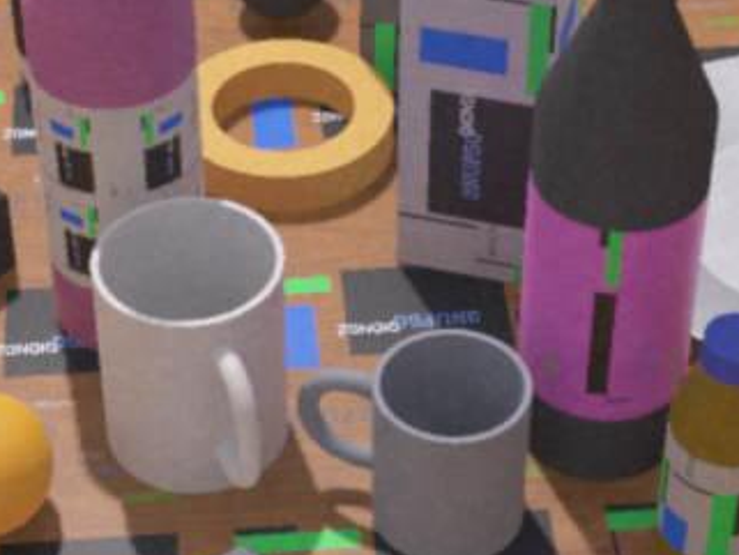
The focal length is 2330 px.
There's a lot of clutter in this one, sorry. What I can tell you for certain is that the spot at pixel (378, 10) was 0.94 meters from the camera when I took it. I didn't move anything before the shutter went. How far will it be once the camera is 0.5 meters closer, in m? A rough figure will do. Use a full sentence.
That would be 0.44 meters.
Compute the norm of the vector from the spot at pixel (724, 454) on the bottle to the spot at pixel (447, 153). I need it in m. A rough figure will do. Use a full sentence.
In the real scene, the spot at pixel (724, 454) on the bottle and the spot at pixel (447, 153) are separated by 0.17 meters, point to point.
